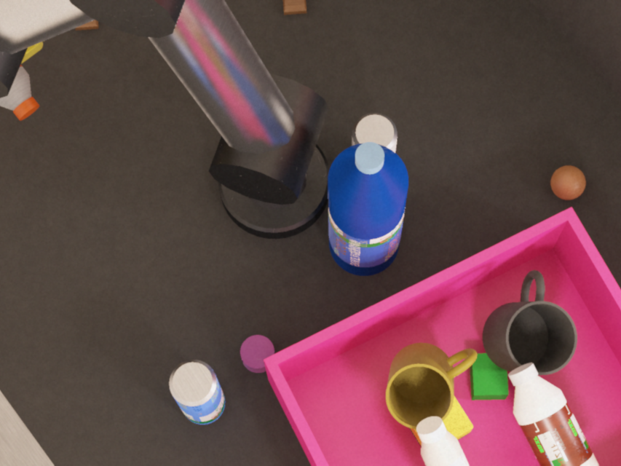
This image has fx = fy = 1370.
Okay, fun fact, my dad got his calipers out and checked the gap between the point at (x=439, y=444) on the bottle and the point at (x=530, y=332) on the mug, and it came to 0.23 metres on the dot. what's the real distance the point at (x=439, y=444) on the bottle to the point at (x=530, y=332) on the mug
0.23 metres
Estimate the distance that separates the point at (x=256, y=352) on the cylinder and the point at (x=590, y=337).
0.43 metres
